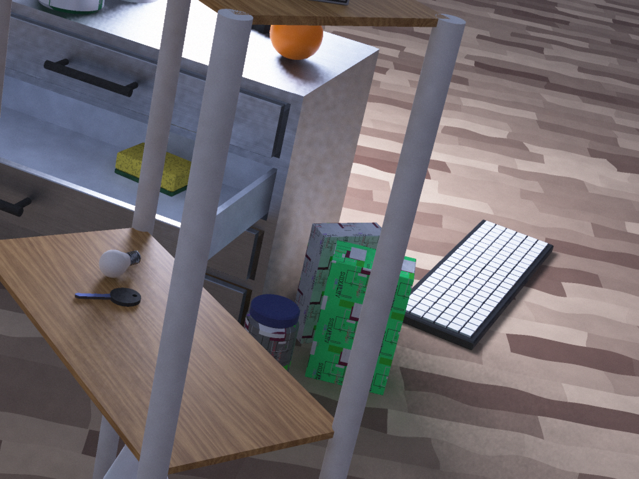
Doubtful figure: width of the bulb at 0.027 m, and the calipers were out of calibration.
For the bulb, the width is 0.02 m.
